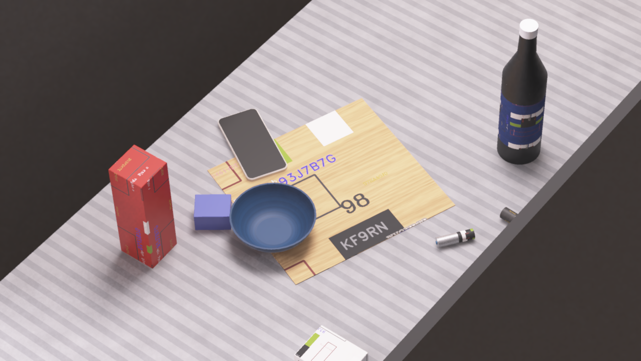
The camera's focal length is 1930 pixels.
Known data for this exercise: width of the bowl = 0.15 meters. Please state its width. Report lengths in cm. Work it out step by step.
Actual size = 15.0 cm, as given
No estimate is needed, so the answer is 15.0 cm.
